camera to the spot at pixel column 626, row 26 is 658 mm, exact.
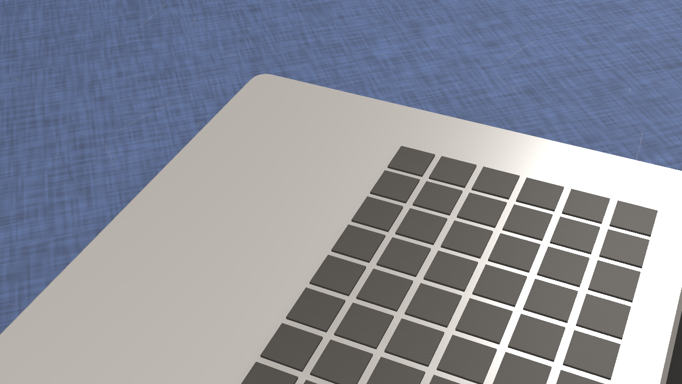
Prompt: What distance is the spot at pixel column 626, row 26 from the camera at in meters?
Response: 0.658

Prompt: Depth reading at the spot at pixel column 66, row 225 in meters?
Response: 0.498

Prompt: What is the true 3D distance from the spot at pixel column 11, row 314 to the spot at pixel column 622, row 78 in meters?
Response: 0.419

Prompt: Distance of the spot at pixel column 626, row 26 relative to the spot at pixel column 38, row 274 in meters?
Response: 0.454

